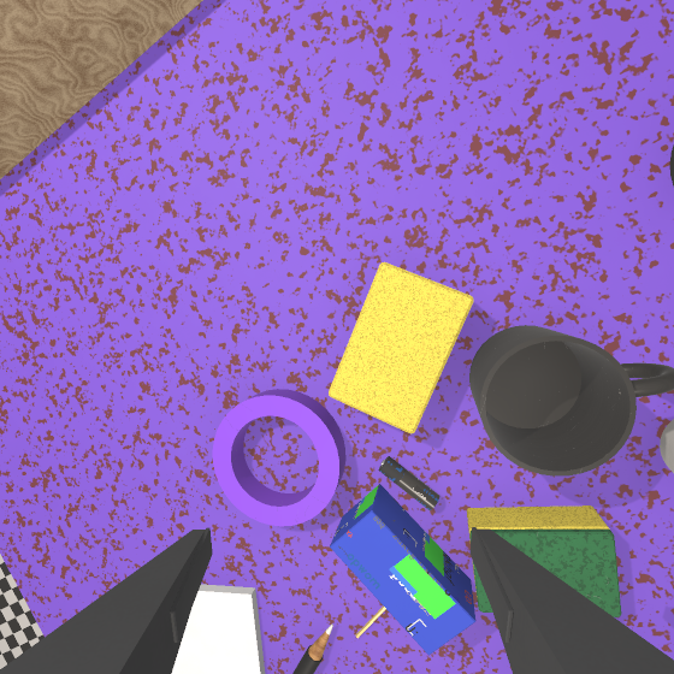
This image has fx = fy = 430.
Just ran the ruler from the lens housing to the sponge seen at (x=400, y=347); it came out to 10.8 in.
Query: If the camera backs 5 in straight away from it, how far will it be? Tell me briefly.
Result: It works out to 15.8 in.
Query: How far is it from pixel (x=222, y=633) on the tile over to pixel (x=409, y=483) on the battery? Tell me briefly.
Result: 8.3 in
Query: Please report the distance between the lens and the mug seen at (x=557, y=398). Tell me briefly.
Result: It's 11.3 in away.
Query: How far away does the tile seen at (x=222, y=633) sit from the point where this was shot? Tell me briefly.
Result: 14.1 in.
